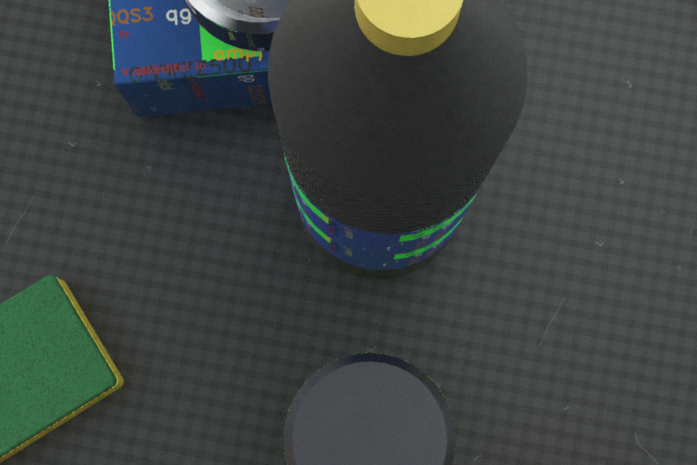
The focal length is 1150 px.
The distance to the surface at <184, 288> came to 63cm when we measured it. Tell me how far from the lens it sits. Using the given value, 63cm.
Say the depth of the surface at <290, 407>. The depth is 51.1cm.
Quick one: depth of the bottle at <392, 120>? The depth is 36.3cm.
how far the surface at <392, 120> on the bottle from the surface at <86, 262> 31.6cm
